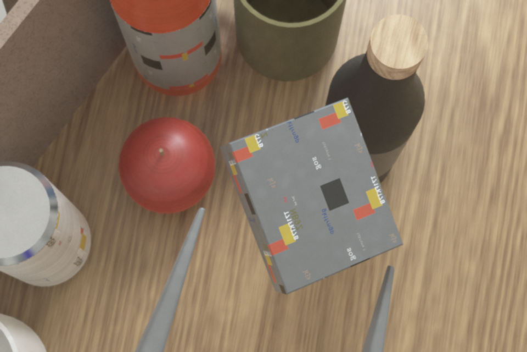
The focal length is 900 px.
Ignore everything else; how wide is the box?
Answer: roughly 71 mm
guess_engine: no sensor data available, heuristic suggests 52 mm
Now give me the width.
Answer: Approximately 71 mm.
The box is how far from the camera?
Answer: Around 462 mm.
